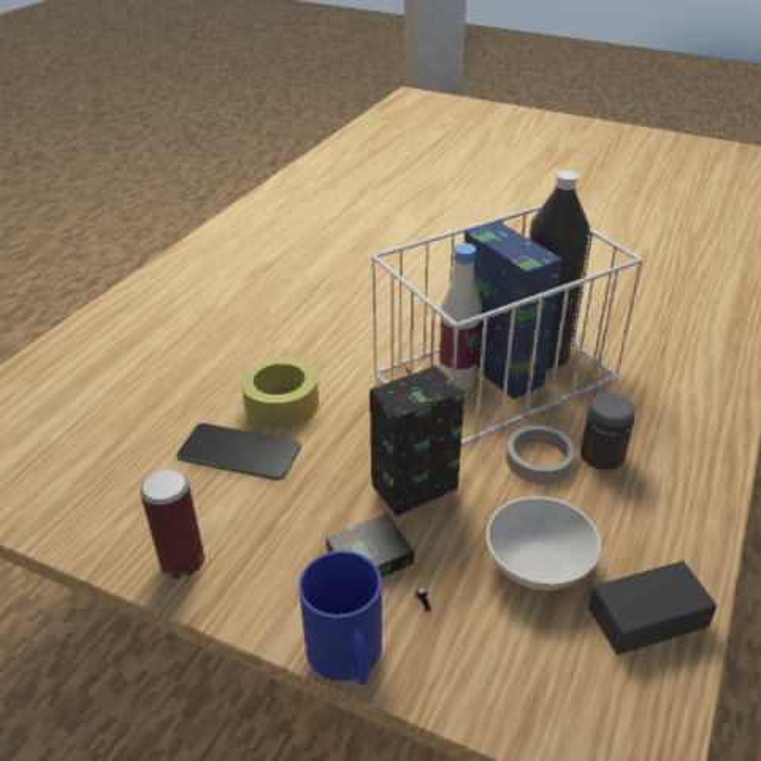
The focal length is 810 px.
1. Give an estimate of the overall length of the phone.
16 cm
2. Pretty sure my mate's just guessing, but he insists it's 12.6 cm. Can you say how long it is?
16 cm
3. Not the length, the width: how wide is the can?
4.9 cm
